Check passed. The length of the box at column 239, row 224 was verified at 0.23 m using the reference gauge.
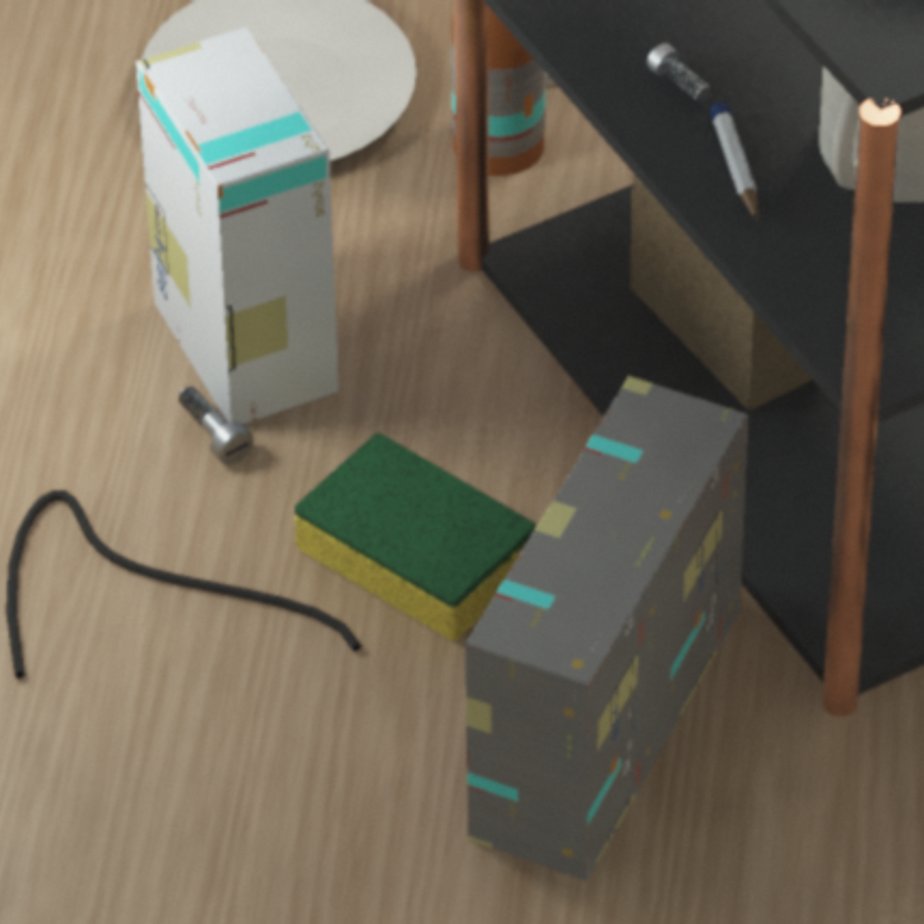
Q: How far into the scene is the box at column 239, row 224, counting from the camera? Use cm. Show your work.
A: Actual size ≈ 23.0 cm (as stated)
Endpoints: (227, 32), (255, 417)
Apparent size = √((255 − 227)² + (417 − 32)²) = 386 px
Focal length ≈ 5240 px
Distance = focal length × actual size ÷ apparent size = 5240 × 23.0 ÷ 386 = 312.2 cm
